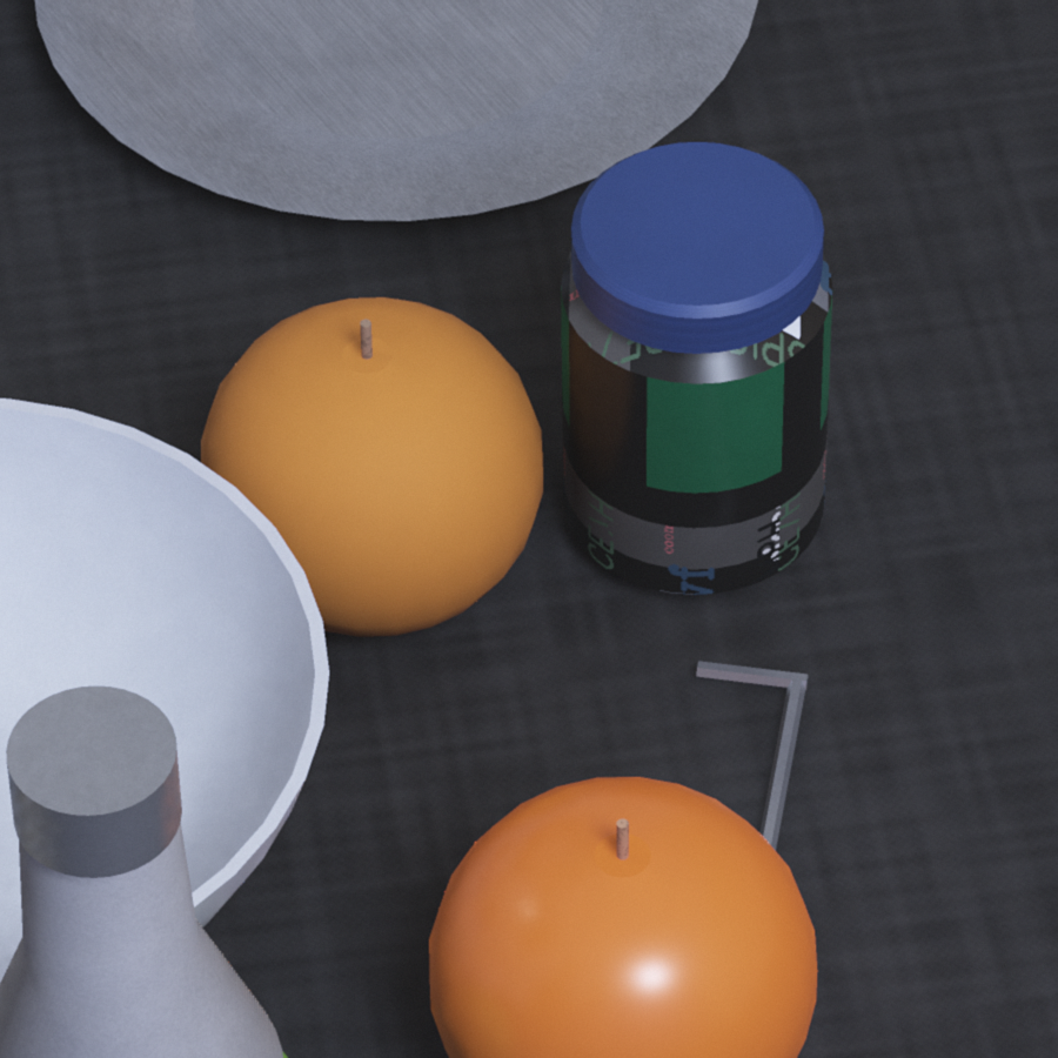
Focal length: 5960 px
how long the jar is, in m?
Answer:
0.11 metres
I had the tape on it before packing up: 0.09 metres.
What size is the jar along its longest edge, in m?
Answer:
0.09 metres
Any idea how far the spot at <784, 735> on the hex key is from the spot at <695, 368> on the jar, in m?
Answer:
0.08 metres
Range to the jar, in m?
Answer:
1.13 metres
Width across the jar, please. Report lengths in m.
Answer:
0.05 metres
